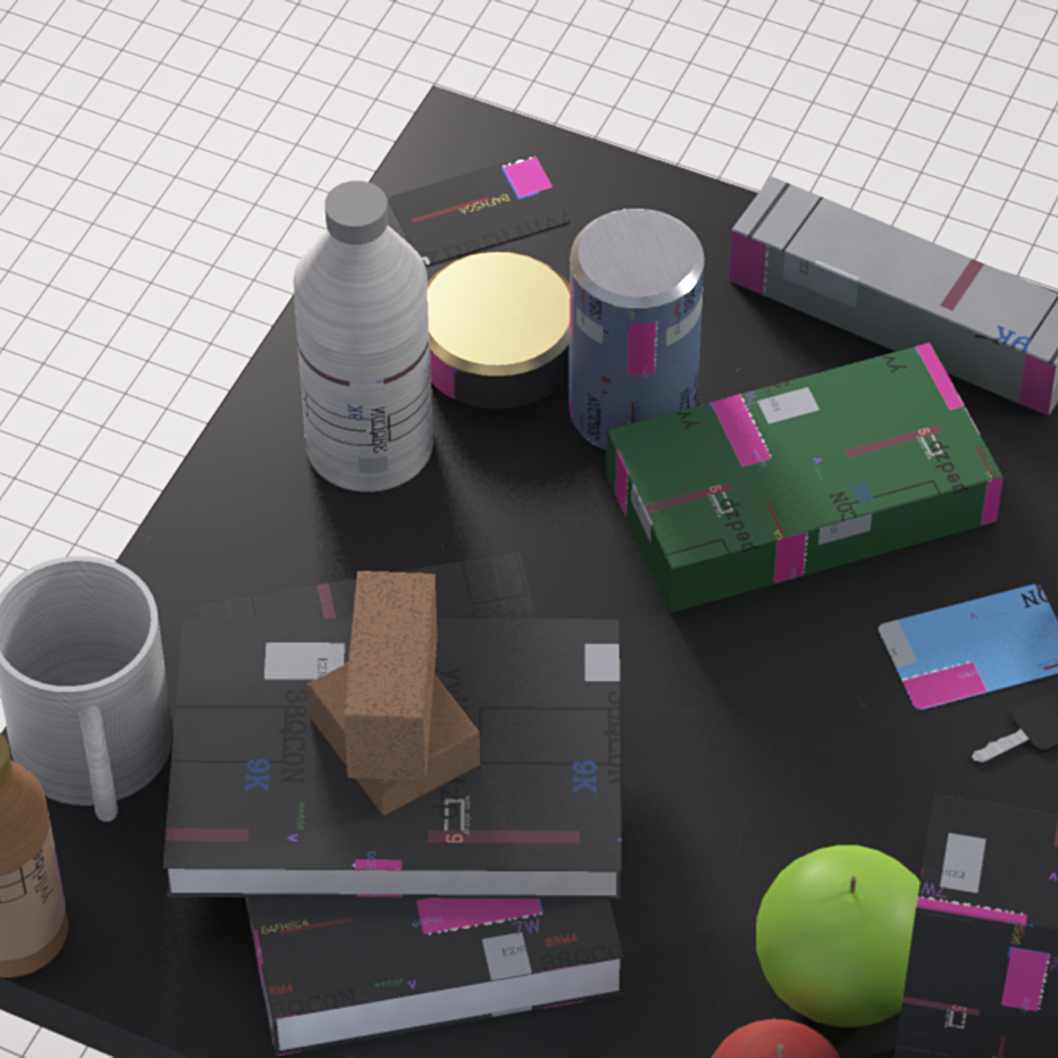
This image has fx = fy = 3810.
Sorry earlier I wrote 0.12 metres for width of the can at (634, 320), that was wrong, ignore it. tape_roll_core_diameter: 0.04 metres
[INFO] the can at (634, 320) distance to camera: 1.87 metres
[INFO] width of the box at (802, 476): 0.1 metres
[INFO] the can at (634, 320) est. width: 0.06 metres
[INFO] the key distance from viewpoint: 1.84 metres
